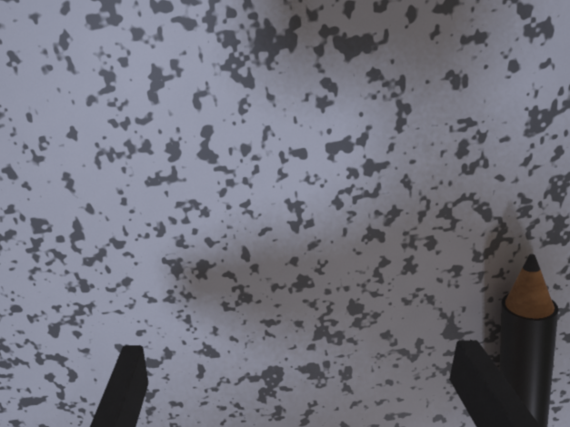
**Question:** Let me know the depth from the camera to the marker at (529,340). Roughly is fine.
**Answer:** The camera is 6 in from the marker at (529,340).

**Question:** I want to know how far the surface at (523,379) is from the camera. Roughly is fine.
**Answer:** Its depth is about 6 in.

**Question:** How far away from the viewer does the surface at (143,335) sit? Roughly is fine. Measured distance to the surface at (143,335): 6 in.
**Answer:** The depth is 6 in.

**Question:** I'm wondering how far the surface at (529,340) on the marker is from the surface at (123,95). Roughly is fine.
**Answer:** Straight line: 6 in.

